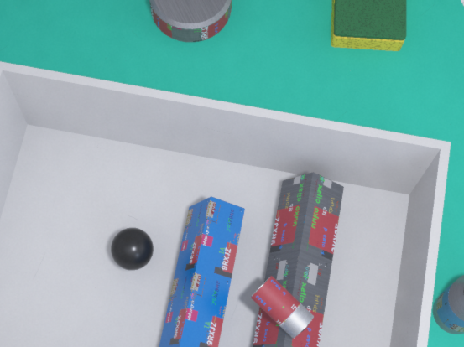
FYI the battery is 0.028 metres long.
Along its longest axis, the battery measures 0.028 metres.
